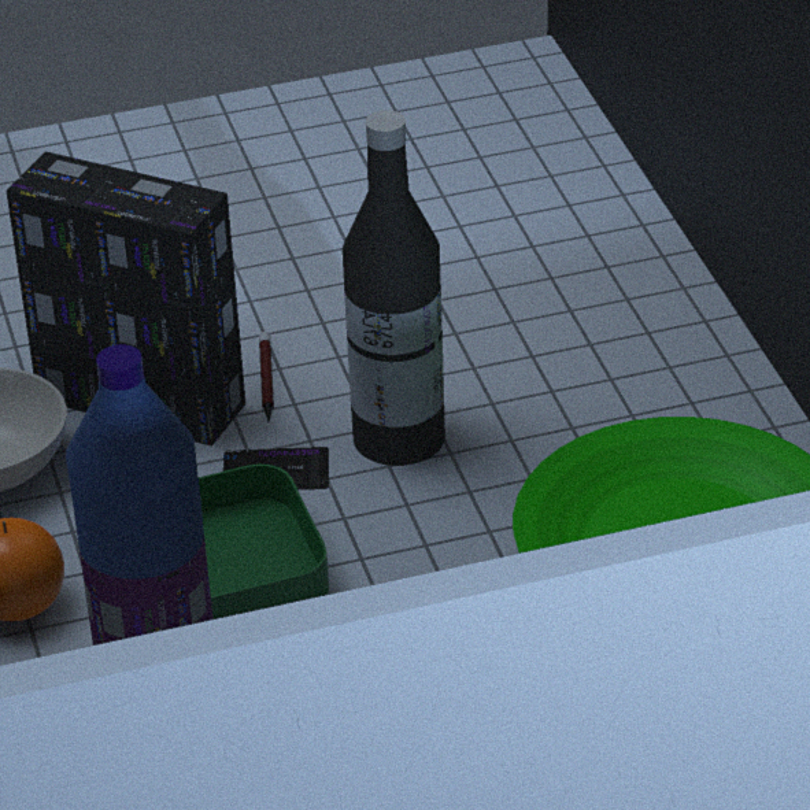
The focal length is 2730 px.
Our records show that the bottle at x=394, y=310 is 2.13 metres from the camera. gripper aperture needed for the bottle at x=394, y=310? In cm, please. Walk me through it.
Distance from the camera = 213.0 cm (as stated)
Edges: (344, 289), (441, 285)
Size in the image = sqrt((441 - 344)^2 + (289 - 285)^2) = 97 px
Physical size = distance from the camera * size in the image / focal length = 213.0 * 97 / 2730 = 7.6 cm
